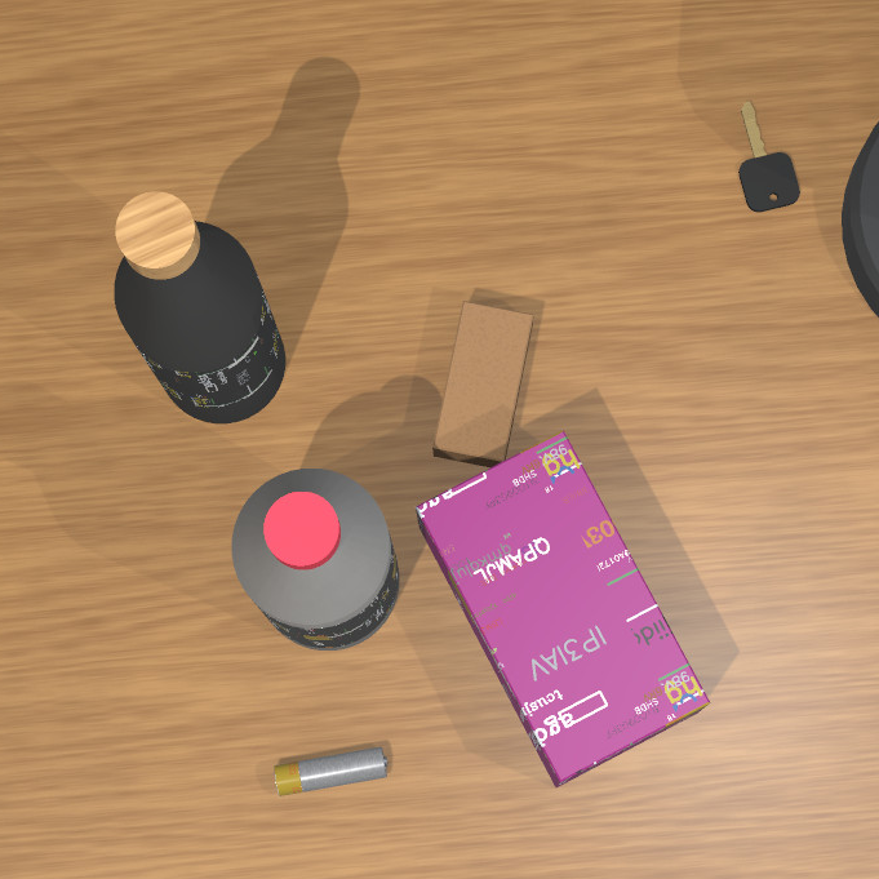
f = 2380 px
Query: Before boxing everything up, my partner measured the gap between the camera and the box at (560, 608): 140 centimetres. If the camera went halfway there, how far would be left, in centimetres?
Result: 70 centimetres
